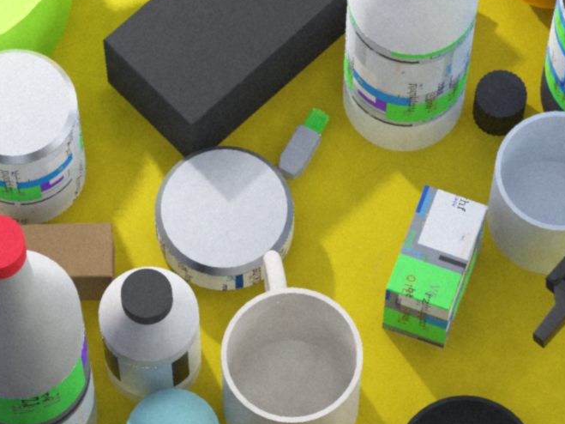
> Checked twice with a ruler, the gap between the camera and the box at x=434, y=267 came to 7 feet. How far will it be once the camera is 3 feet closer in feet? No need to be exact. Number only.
4
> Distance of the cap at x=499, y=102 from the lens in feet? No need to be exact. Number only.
7
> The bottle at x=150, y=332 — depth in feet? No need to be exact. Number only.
7
